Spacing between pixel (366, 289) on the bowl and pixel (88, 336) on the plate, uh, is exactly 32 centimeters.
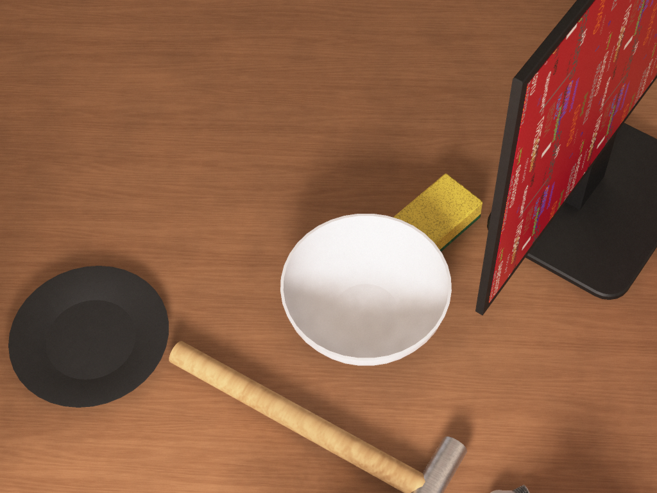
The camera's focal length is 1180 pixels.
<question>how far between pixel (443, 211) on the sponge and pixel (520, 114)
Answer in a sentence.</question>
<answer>From pixel (443, 211) on the sponge to pixel (520, 114) it is 46.7 centimeters.</answer>
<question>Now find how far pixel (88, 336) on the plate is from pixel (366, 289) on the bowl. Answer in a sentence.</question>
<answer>Measured in 3D, the distance from pixel (366, 289) on the bowl to pixel (88, 336) on the plate is 32 centimeters.</answer>
